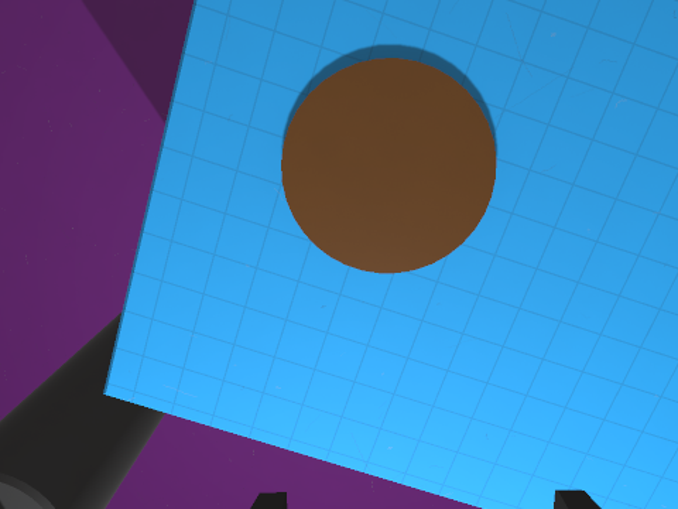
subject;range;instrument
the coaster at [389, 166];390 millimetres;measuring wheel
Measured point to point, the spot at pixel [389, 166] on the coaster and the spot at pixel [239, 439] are 1499 millimetres apart.
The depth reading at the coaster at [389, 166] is 390 millimetres.
